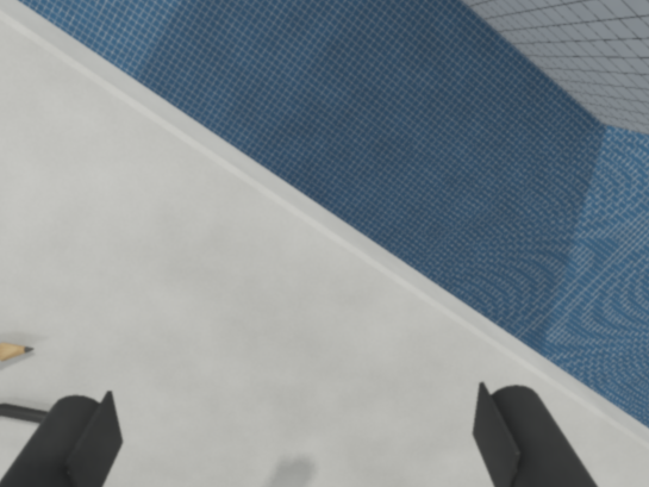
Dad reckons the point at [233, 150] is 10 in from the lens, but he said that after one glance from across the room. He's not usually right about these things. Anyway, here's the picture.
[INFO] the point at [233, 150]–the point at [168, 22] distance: 37 in
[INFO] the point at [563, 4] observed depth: 28 in
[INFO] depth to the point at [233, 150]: 8 in
